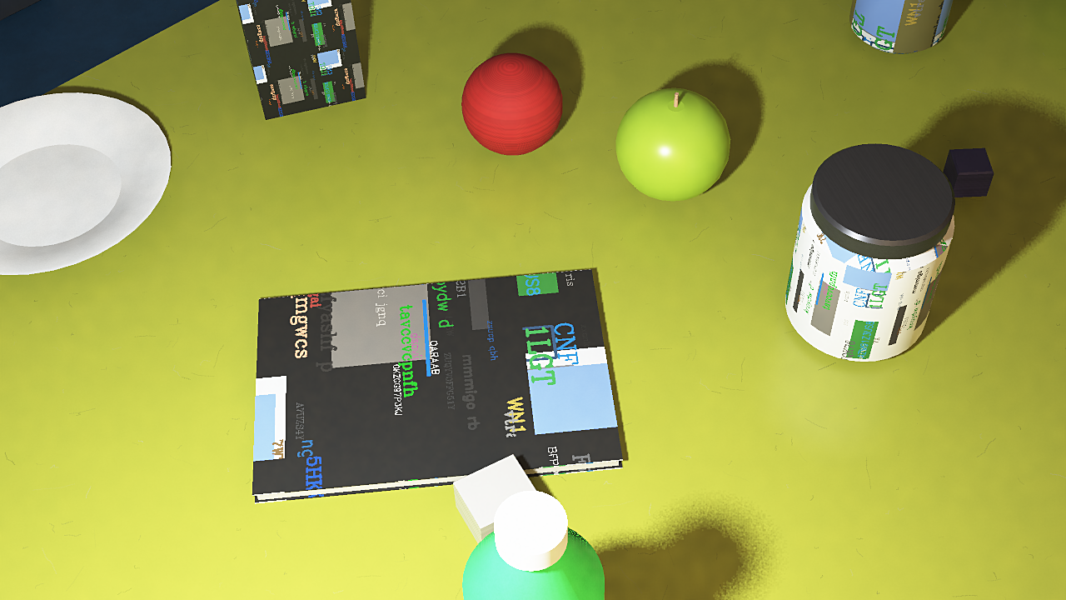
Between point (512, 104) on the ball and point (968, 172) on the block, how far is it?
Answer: 29.2 centimeters
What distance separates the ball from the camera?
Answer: 88.3 centimeters
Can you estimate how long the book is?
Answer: 20.3 centimeters
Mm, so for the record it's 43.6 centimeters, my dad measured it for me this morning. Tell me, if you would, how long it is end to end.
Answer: 43.6 centimeters
